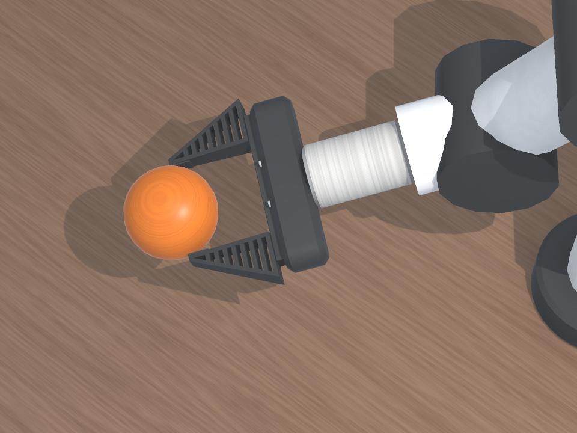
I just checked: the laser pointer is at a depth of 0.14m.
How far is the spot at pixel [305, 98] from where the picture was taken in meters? 1.5m
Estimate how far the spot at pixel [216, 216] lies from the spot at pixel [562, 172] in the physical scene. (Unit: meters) 0.34m
